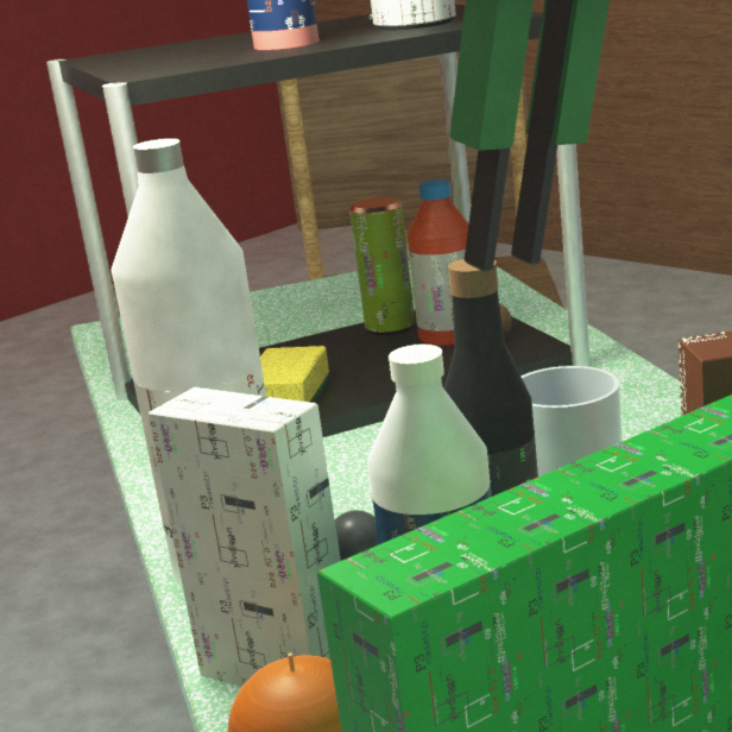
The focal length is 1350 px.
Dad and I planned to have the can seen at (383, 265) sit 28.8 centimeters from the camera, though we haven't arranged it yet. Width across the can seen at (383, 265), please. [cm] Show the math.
Distance: about 137.5 cm
Opposite edges: (358, 269), (408, 262)
Span in the image = sqrt((408 - 358)^2 + (269 - 262)^2) = 50 px
Actual span = distance * span in the image / focal length = 137.5 * 50 / 1350 = 5.1 cm
